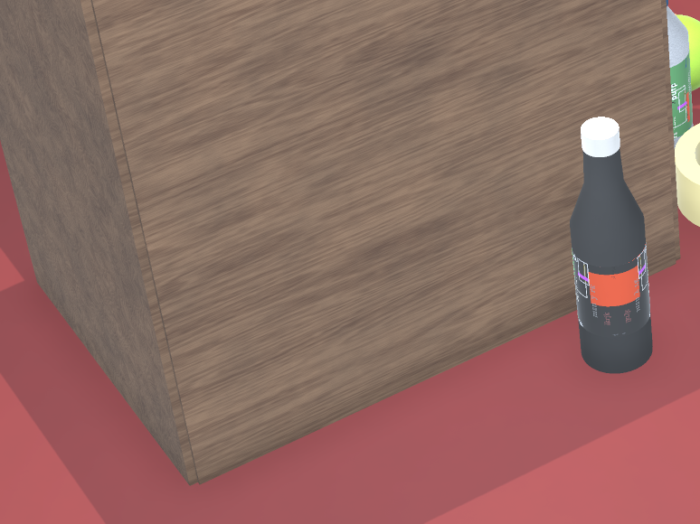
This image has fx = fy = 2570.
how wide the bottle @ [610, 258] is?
approximately 0.06 m
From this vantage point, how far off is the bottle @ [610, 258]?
approximately 2.05 m
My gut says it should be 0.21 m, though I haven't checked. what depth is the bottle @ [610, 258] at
approximately 2.05 m
